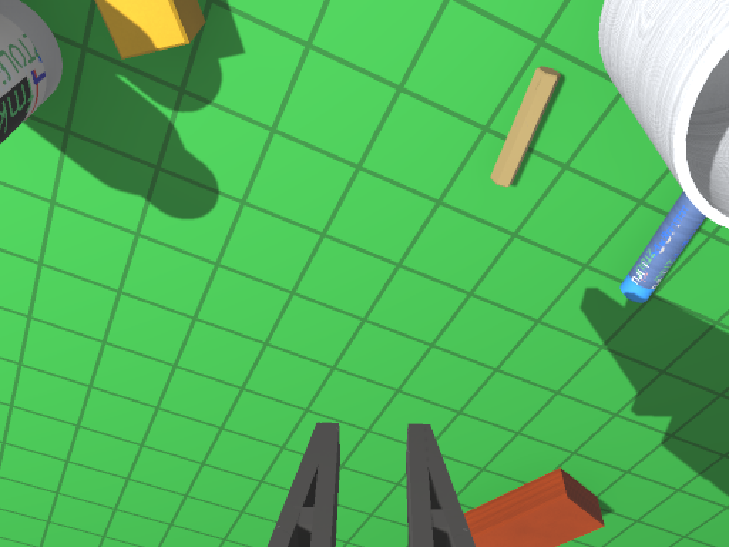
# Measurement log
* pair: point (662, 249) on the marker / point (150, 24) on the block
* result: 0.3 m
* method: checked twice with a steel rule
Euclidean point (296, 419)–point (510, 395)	0.164 m.
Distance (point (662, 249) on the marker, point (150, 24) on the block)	0.3 m.
